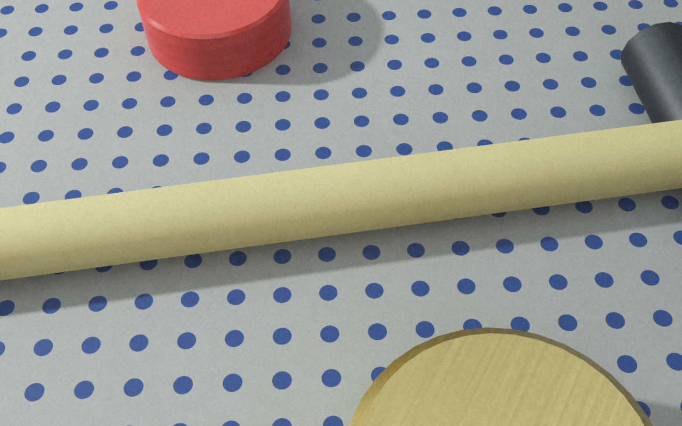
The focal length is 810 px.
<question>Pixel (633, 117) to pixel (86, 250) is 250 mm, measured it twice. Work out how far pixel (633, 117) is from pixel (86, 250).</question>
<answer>250 mm.</answer>
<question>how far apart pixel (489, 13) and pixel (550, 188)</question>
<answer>Approx. 135 mm.</answer>
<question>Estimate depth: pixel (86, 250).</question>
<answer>Approx. 313 mm.</answer>
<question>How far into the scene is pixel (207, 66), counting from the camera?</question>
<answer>Approx. 388 mm.</answer>
